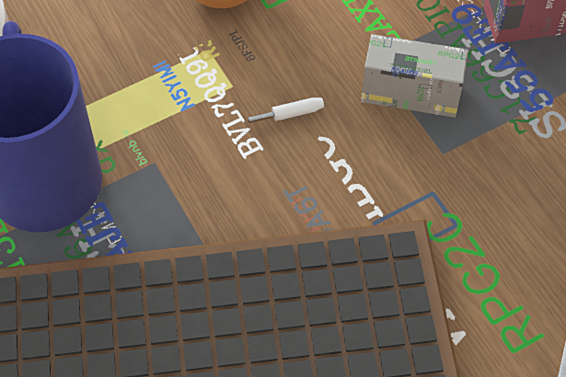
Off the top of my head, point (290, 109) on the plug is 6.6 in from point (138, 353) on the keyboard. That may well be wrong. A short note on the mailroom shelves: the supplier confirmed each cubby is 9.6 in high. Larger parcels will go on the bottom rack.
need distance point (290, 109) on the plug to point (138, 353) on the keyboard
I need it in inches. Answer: 7.8 in
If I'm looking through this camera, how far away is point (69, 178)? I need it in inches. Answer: 29 in
